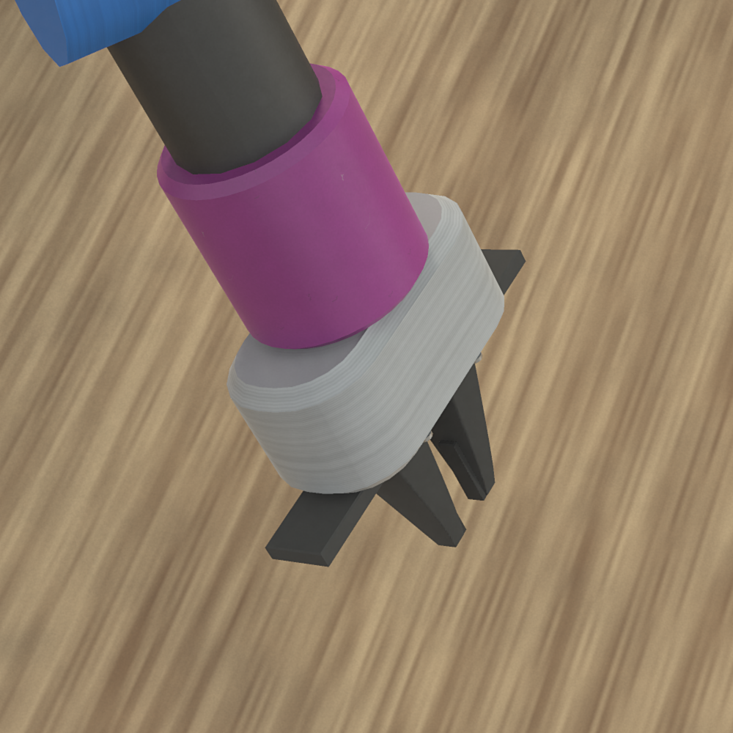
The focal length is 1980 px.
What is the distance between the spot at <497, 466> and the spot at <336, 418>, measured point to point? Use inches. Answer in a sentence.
Measured point to point, the spot at <497, 466> and the spot at <336, 418> are 8 inches apart.
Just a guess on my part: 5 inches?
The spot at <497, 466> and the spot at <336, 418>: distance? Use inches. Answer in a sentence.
The segment joining the spot at <497, 466> and the spot at <336, 418> has a length of 8 inches.
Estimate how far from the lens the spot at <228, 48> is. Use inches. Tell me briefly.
The depth of the spot at <228, 48> is 20 inches.
